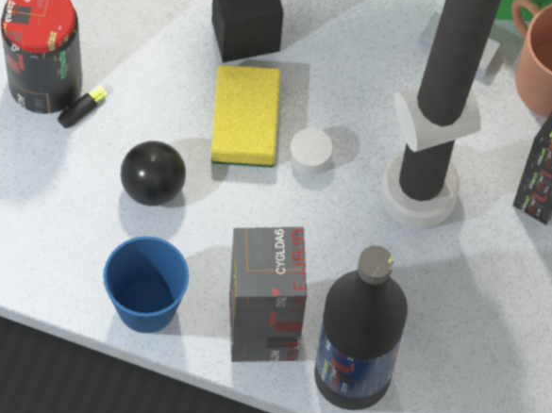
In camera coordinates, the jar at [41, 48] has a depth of 7.9 feet.
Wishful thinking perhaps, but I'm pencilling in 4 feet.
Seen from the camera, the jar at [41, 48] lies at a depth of 7.9 feet.
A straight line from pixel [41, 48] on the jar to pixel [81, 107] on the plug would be 0.5 feet long.
